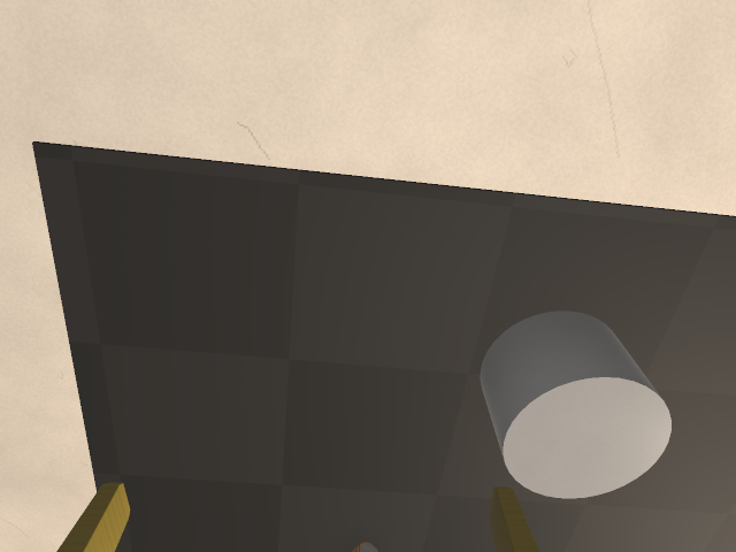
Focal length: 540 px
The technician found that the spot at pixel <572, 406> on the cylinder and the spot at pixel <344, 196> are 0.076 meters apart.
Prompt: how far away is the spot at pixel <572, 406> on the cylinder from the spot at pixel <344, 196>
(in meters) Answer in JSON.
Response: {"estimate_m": 0.076}

